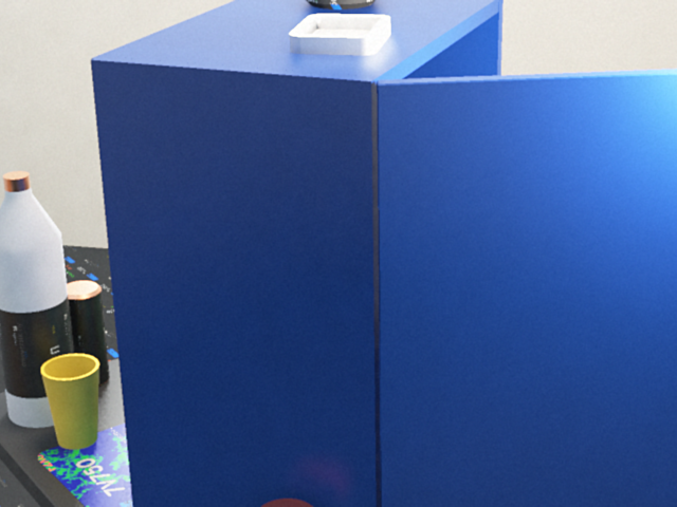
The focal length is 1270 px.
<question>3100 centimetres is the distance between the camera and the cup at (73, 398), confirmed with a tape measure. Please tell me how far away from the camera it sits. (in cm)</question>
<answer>That 3100 centimetres doesn't fit this picture. I'd estimate 146.2 centimetres.</answer>
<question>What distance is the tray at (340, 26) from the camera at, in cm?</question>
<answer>112.6 centimetres.</answer>
